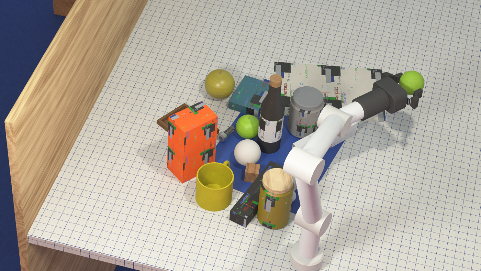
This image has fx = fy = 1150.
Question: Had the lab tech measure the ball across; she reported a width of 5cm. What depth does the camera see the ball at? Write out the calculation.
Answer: True size: about 5.0 cm (as stated)
Edge pixels: (234, 155), (260, 148)
Size in pixels = sqrt((260 - 234)^2 + (155 - 148)^2) = 27 px
Depth = focal length * true size / size in pixels = 1150 * 5.0 / 27 = 213.0 cm
